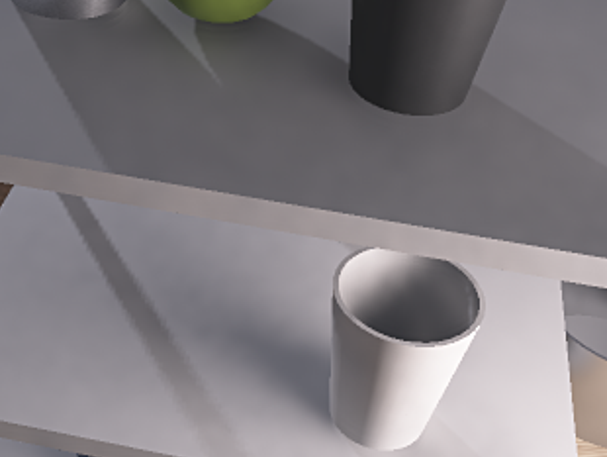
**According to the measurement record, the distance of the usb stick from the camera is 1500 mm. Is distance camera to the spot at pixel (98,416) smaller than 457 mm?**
No.

